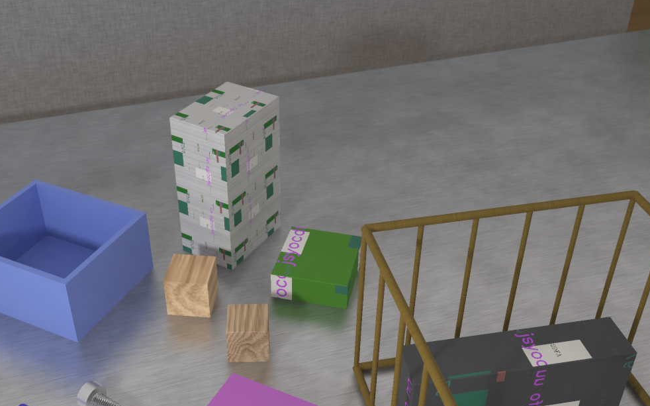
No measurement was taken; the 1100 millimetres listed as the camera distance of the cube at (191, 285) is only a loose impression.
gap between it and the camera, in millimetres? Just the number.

732

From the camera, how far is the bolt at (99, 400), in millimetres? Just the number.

643

